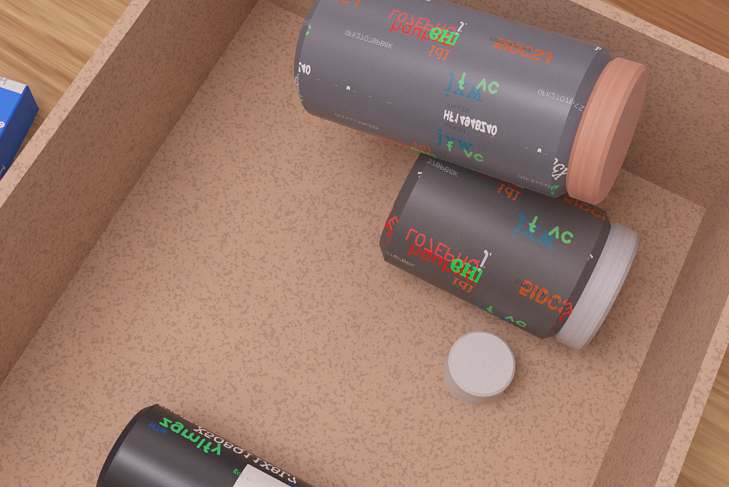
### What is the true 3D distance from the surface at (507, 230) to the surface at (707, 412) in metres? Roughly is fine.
approximately 0.15 meters

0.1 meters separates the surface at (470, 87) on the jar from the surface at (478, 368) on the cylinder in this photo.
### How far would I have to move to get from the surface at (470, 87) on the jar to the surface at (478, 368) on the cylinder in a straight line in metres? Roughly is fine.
0.1 meters

